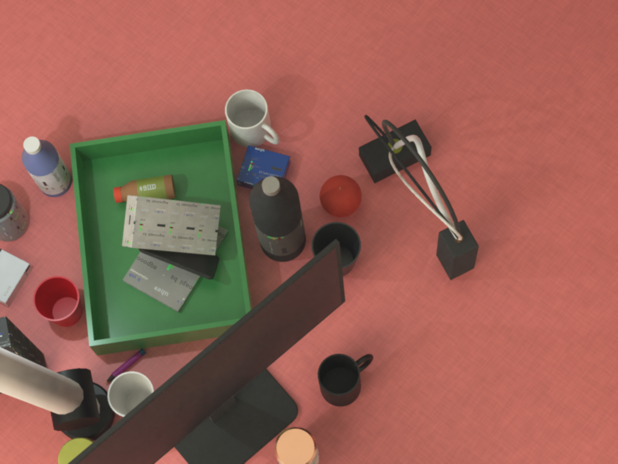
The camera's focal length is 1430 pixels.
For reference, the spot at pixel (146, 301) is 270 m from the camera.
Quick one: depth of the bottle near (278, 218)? Close to 249 cm.
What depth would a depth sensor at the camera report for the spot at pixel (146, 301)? 270 m can't be right. It looks like about 270 cm.
